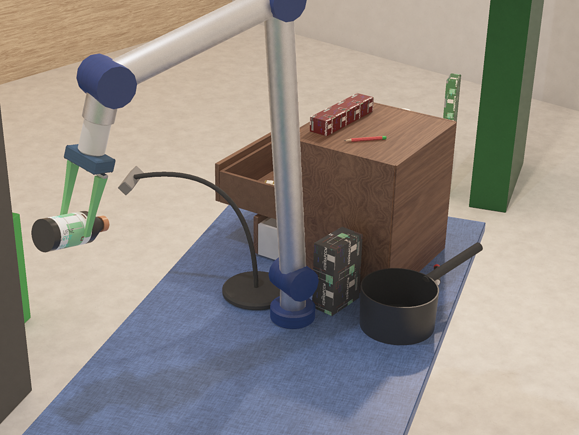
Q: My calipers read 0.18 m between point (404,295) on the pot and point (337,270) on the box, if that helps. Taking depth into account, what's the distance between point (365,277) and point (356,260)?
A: 0.06 m
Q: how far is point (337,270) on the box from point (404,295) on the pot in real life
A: 0.18 m
